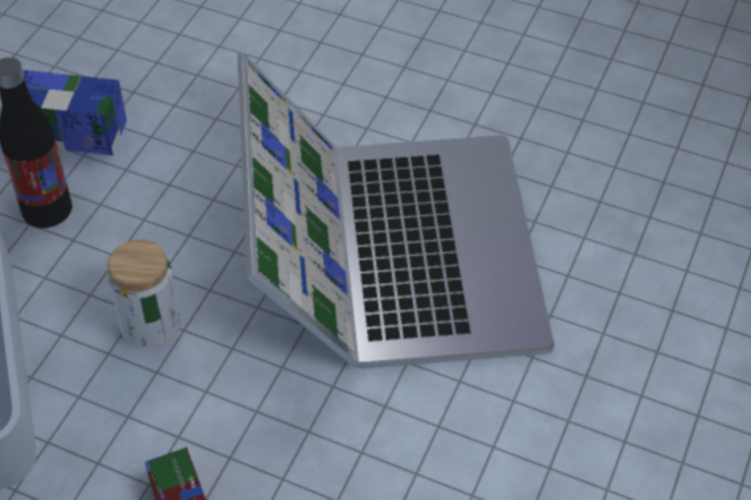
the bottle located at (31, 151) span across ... 0.06 metres
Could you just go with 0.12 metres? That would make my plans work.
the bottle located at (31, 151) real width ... 0.06 metres
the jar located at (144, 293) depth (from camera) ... 1.39 metres
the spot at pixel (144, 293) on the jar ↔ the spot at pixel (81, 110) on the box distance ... 0.31 metres
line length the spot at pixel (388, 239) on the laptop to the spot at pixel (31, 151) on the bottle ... 0.41 metres
